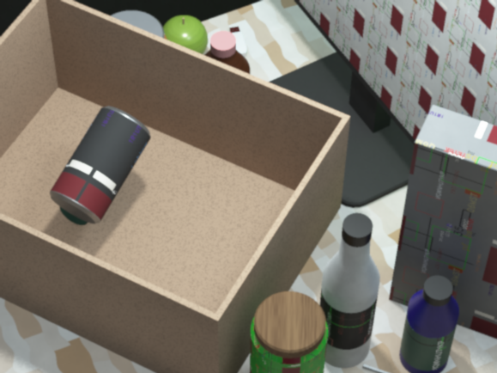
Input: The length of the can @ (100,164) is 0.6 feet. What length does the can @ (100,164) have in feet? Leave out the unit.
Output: 0.6
